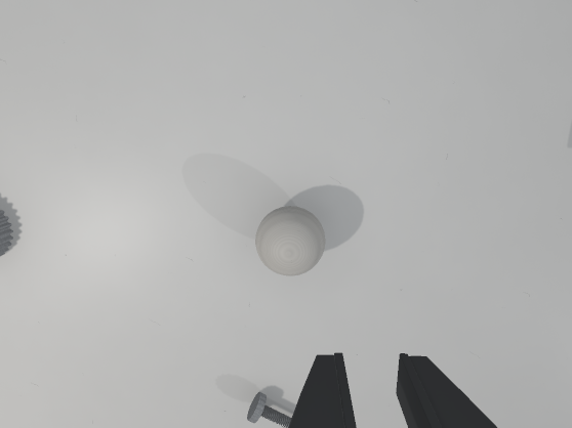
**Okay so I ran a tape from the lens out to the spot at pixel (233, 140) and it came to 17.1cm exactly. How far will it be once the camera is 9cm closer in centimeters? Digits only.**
8.1

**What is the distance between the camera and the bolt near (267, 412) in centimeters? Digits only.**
19.9

